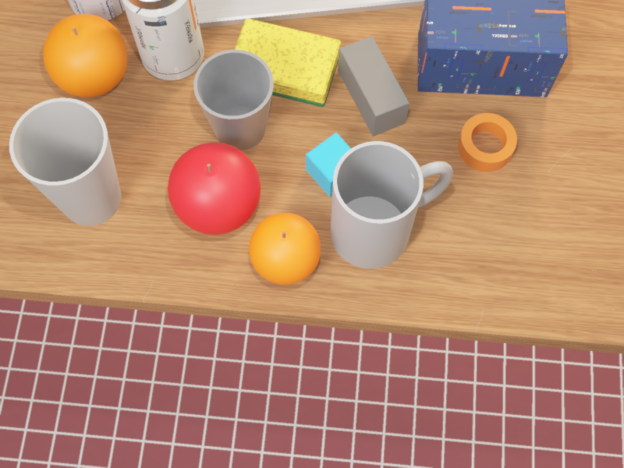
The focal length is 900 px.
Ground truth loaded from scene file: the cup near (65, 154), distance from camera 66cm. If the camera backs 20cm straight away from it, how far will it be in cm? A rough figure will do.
86cm
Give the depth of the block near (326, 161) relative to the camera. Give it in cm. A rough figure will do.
67cm
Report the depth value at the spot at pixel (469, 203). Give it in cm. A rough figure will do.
69cm
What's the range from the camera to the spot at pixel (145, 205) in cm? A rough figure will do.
68cm
